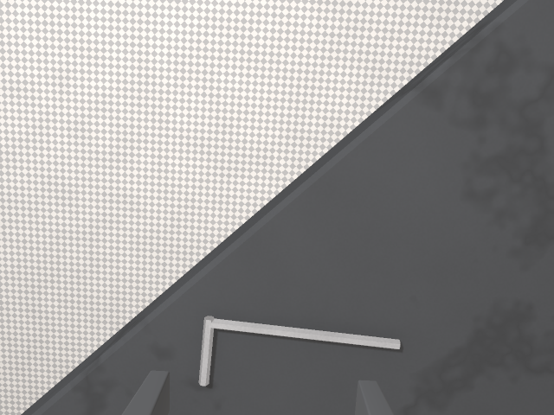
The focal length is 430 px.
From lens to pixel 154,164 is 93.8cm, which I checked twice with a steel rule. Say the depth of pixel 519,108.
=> Roughly 12.6cm
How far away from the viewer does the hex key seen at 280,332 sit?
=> Roughly 13.8cm
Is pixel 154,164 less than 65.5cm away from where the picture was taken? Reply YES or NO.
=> NO
